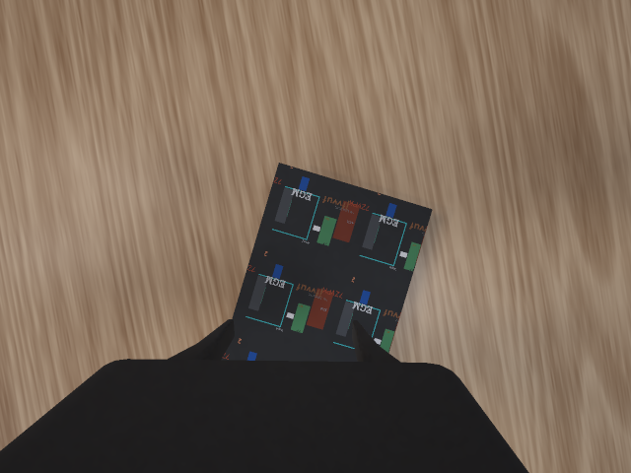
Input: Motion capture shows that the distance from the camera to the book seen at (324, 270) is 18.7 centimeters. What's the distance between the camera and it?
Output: The book seen at (324, 270) is at a depth of 18.7 centimeters.
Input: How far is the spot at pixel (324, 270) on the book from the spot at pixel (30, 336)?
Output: A string stretched from the spot at pixel (324, 270) on the book to the spot at pixel (30, 336) would measure 26.5 centimeters.
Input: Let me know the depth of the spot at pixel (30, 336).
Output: The camera is separated from the spot at pixel (30, 336) by 20.2 centimeters.
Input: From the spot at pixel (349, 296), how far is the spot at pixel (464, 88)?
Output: The 3D distance between the spot at pixel (349, 296) and the spot at pixel (464, 88) comes to 20.9 centimeters.
